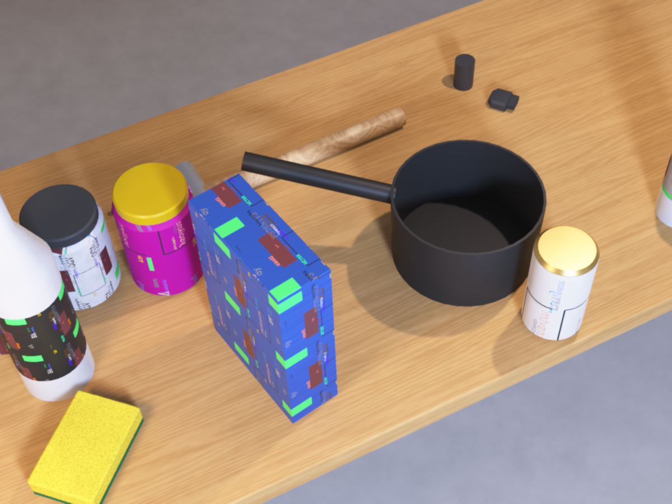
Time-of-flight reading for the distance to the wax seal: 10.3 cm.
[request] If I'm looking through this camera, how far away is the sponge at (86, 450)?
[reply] 102.1 cm
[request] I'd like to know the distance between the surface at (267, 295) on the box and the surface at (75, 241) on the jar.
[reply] 27.3 cm
